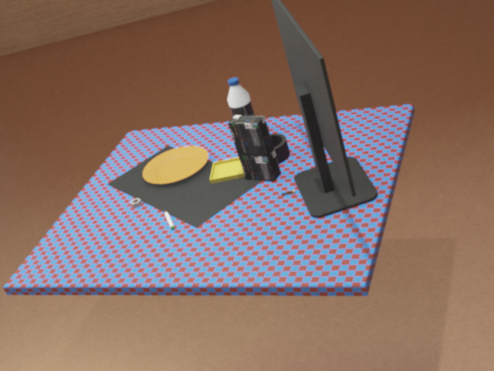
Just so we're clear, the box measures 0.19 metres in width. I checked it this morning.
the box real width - 0.19 metres
